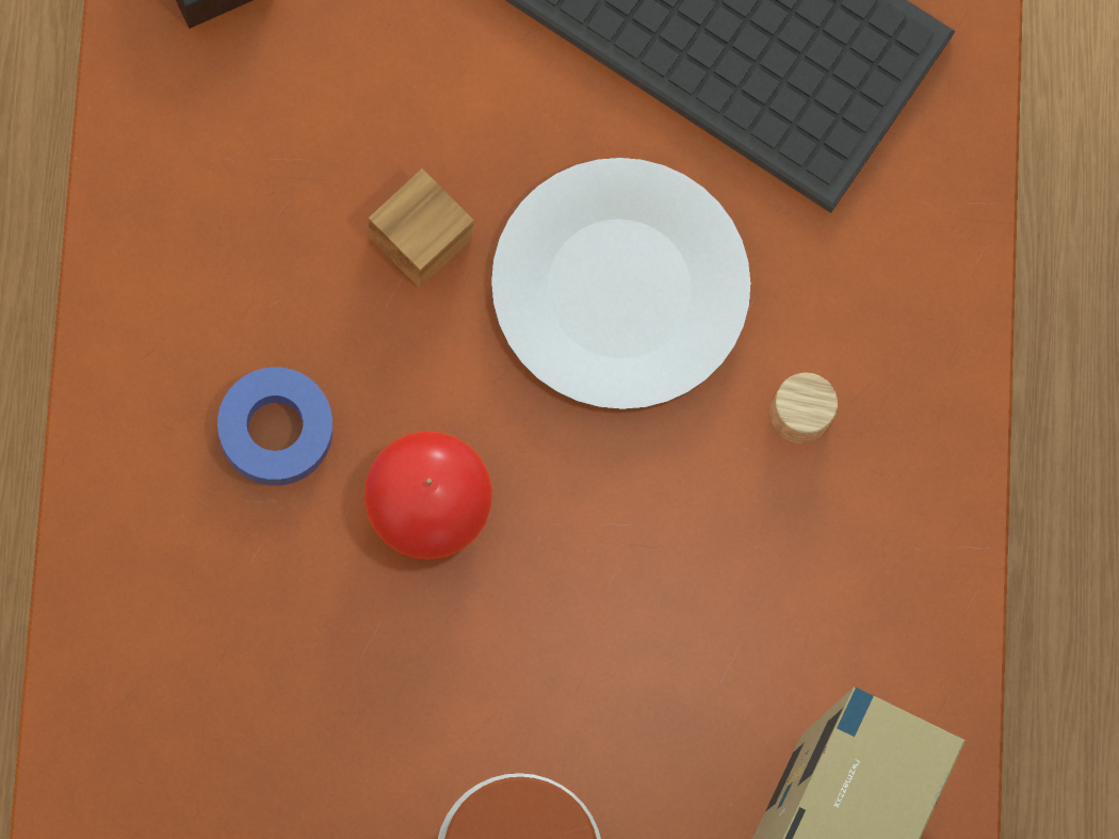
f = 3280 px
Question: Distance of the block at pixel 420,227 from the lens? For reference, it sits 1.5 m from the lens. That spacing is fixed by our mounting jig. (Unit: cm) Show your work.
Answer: Distance from the camera = 150.0 cm (your figure)
There's nothing to calculate: the depth is 150.0 cm.
